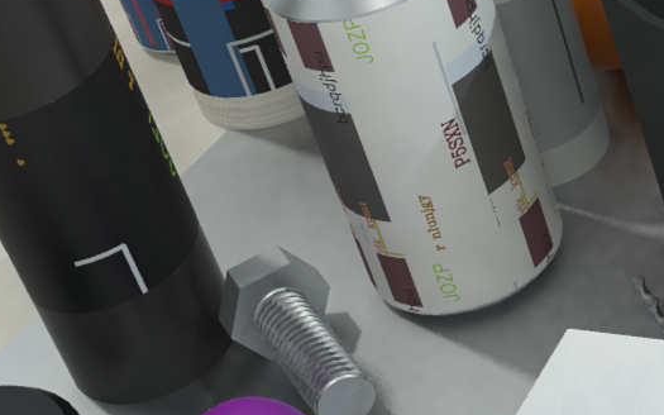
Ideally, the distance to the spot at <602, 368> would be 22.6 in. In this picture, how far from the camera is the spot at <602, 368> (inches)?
21.6 in
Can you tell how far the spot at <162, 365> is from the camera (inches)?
26.6 in
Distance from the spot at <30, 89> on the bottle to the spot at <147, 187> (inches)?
2.2 in
